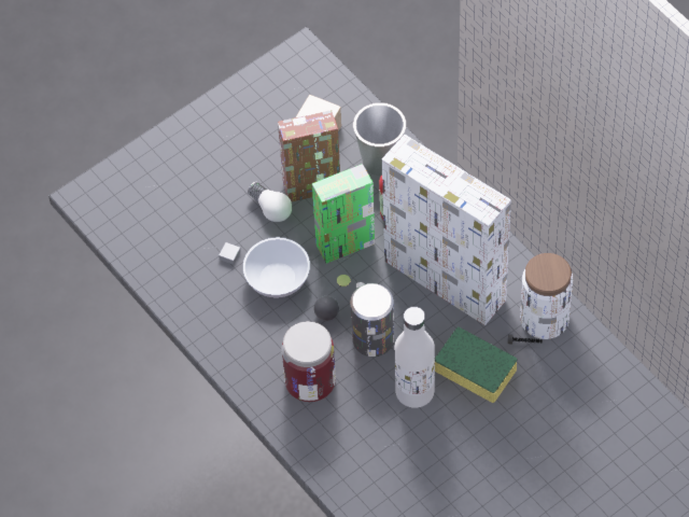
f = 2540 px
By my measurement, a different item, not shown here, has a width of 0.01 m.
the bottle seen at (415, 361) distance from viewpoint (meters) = 3.81
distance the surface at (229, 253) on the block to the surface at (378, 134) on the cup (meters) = 0.32
